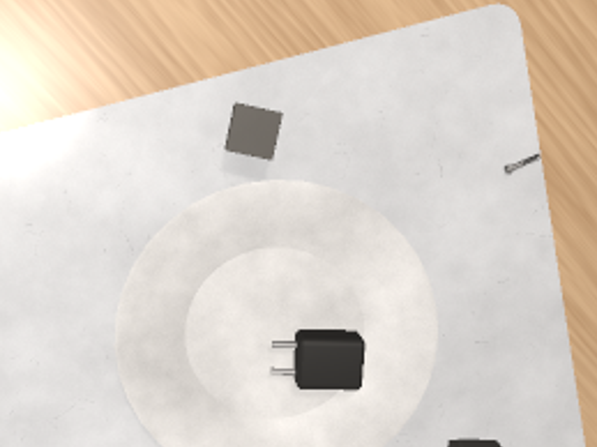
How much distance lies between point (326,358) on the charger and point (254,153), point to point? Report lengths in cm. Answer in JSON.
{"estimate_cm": 14}
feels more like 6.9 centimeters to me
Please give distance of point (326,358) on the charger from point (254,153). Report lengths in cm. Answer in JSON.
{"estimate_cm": 14}
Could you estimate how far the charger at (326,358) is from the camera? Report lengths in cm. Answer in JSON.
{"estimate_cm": 41.2}
